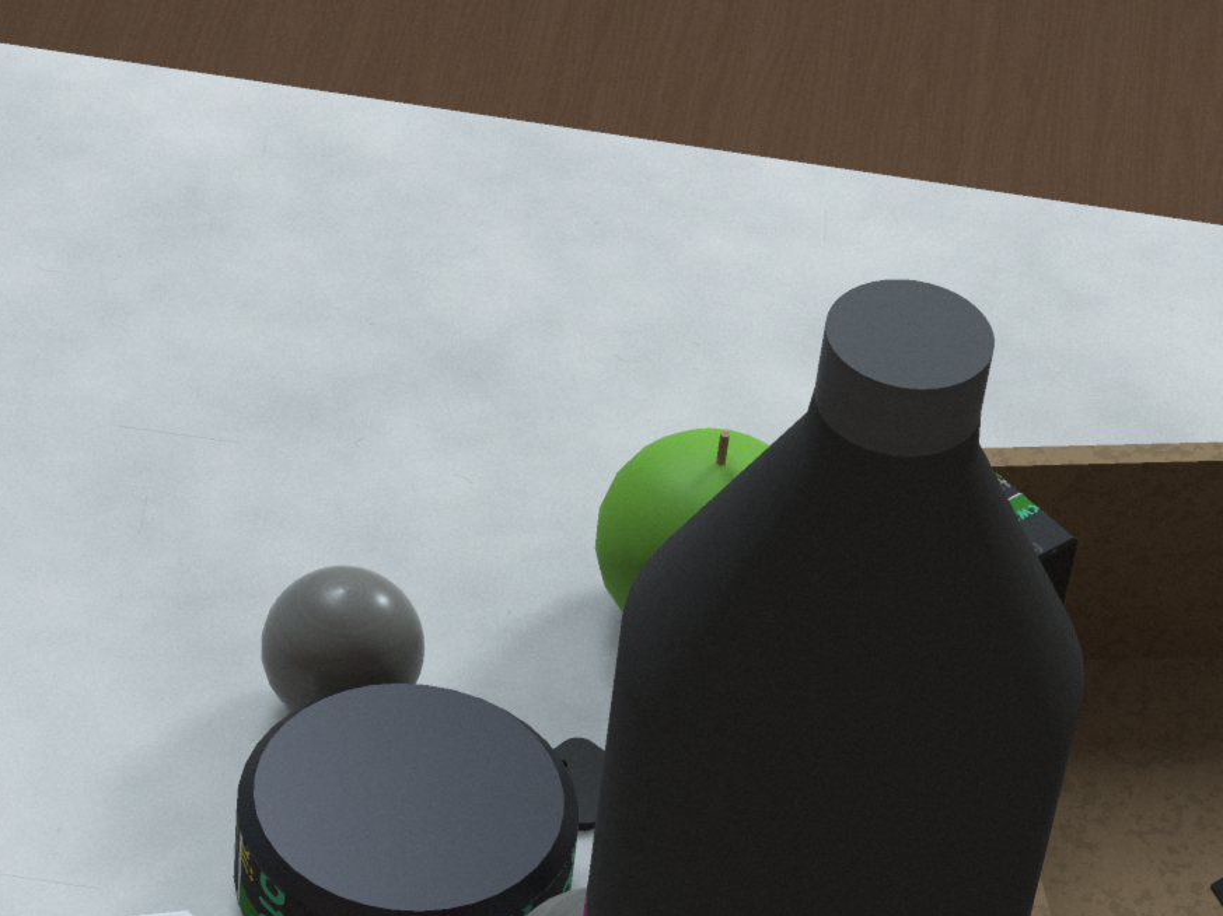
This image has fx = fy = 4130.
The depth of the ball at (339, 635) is 105.6 cm.
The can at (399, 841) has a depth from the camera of 101 cm.
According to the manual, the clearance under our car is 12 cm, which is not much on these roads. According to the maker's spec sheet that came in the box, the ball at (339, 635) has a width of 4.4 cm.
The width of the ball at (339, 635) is 4.4 cm.
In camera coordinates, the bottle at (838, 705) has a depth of 79.6 cm.
